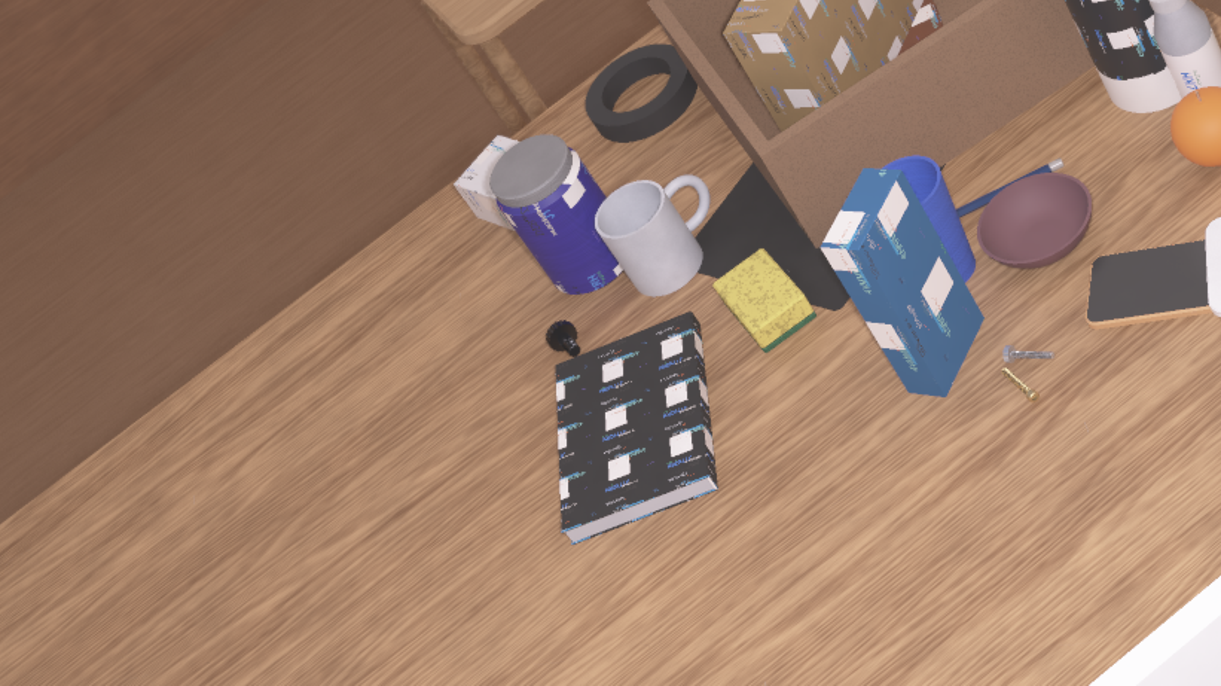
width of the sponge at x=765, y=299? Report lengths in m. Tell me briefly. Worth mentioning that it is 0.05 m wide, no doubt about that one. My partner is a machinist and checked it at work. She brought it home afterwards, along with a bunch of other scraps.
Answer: 0.05 m wide.
